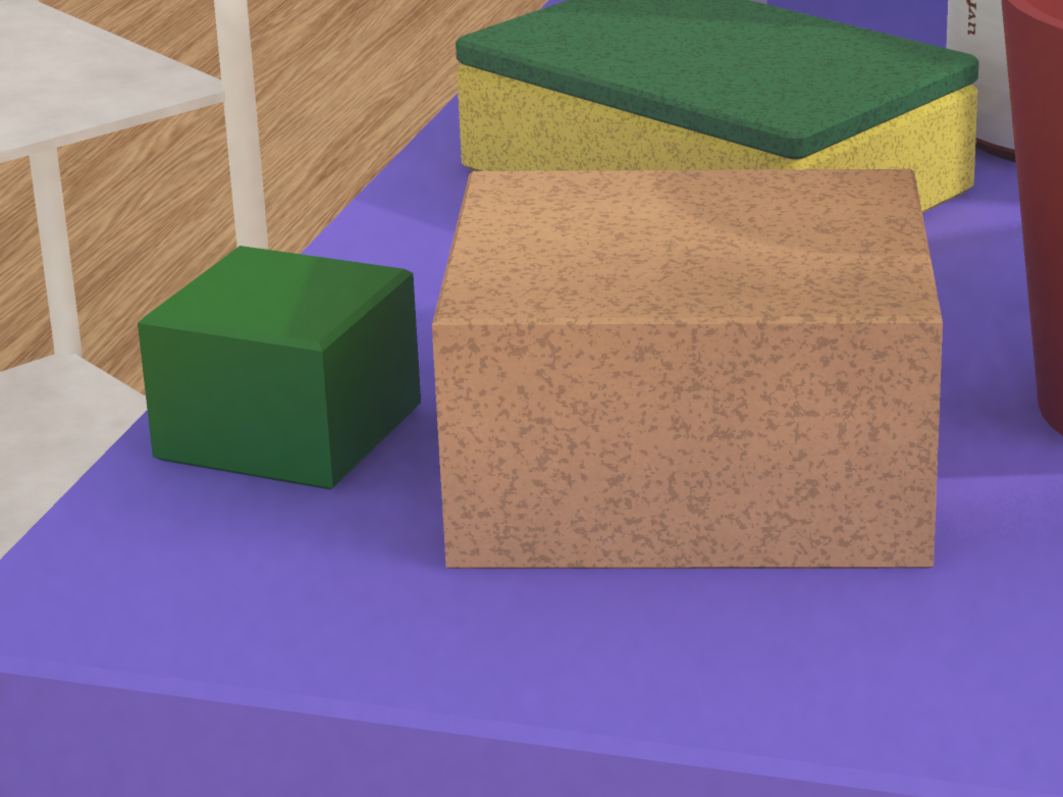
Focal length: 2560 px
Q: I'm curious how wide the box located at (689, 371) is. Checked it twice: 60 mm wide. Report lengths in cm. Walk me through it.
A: Real size = 6.0 cm (given)
Answer: 6.0 cm
